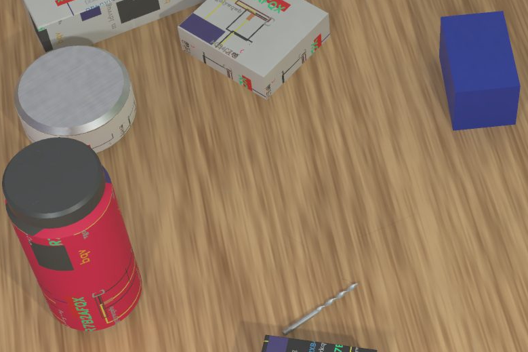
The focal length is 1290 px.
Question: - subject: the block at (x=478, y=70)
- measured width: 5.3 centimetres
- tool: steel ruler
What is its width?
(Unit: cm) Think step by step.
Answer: Real size = 5.3 cm (as stated)
No estimate is needed, so the answer is 5.3 cm.
